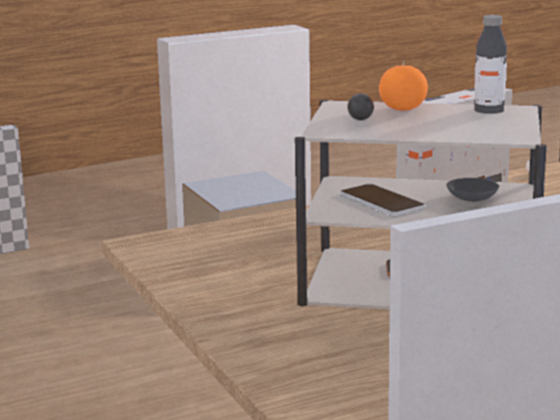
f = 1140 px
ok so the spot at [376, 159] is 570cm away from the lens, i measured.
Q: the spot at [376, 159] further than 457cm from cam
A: yes
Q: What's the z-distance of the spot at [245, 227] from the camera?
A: 238cm
